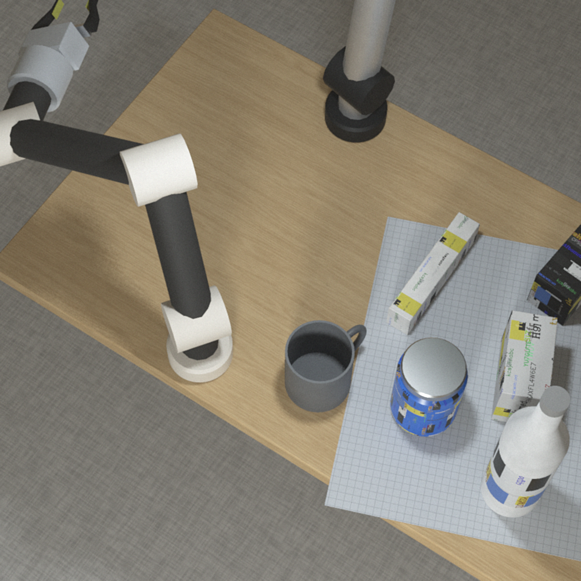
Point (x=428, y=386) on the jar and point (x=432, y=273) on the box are 0.22 metres apart.
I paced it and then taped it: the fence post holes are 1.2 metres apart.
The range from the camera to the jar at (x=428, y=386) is 1.55 metres.
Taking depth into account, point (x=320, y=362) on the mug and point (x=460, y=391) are 0.22 metres apart.
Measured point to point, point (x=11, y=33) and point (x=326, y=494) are 1.25 metres apart.
